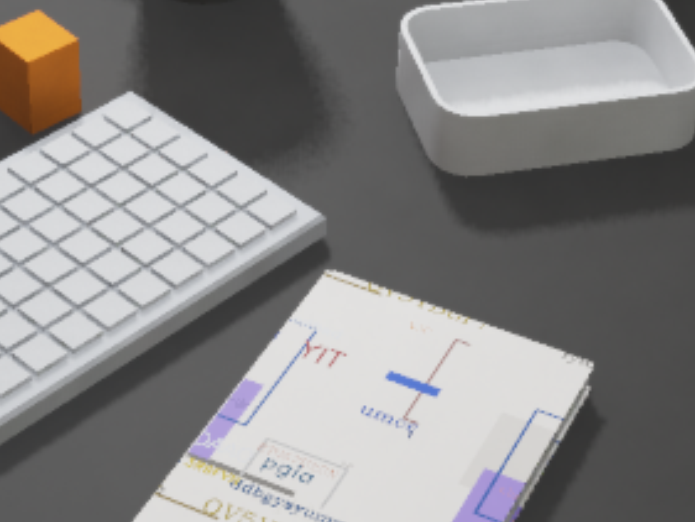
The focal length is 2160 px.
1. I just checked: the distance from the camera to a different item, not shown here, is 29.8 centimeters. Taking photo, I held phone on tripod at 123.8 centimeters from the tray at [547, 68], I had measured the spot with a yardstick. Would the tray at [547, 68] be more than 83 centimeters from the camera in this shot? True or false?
true
